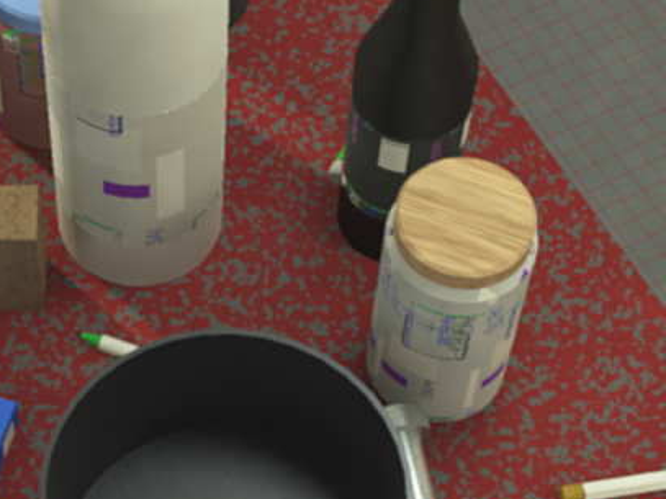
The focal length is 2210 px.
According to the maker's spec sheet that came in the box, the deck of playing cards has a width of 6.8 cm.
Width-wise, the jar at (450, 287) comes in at 6.8 cm.
